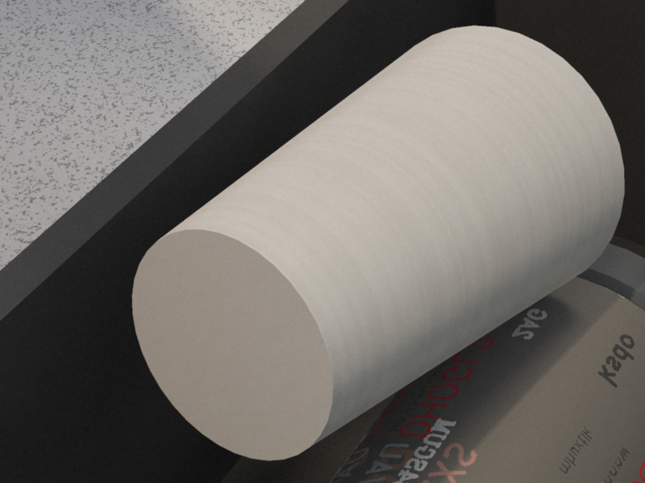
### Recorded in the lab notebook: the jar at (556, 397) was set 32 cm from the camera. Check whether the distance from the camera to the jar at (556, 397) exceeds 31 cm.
Yes

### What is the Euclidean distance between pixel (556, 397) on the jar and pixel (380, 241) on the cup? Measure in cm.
~8 cm

